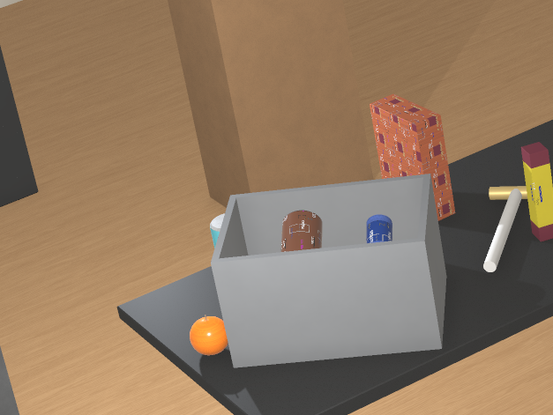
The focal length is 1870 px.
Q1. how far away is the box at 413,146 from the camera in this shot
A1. 3.69 m

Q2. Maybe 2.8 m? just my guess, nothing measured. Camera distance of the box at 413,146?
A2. 3.69 m

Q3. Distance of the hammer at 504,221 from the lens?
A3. 3.65 m

